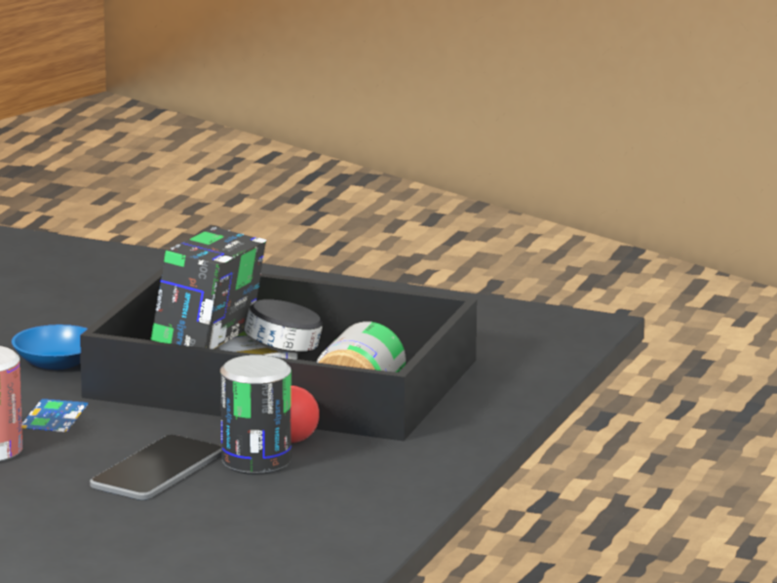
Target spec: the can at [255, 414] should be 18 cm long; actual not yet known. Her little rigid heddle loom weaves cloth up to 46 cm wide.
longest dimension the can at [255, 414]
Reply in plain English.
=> The longest visible dimension of the can at [255, 414] is 13 cm.
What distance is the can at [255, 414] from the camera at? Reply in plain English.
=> The scene depth at the can at [255, 414] is 359 cm.
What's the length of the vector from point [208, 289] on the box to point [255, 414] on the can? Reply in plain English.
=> Point [208, 289] on the box and point [255, 414] on the can are 24 cm apart.
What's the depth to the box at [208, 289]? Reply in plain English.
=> The distance between the lens and the box at [208, 289] is 377 cm.
